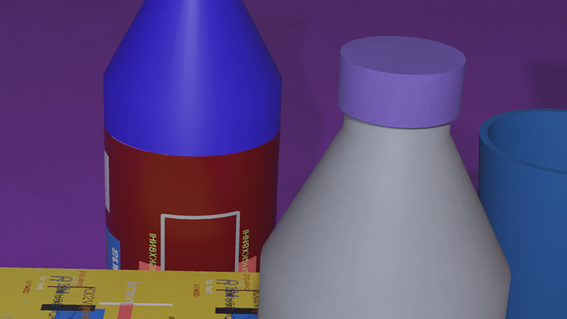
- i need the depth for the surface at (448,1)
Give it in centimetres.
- 103.2 centimeters
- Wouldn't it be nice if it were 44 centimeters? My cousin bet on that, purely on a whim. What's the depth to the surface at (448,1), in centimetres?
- 103.2 centimeters
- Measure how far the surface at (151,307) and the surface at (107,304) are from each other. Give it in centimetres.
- 1.5 centimeters
